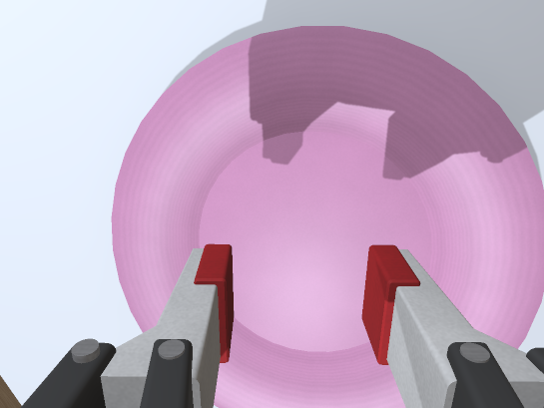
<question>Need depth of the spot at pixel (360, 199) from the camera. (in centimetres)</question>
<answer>roughly 17.7 cm</answer>
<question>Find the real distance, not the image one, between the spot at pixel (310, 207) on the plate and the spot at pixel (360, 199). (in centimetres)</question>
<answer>roughly 2.1 cm</answer>
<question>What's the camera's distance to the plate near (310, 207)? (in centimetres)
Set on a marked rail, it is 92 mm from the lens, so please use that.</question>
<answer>9.2 cm</answer>
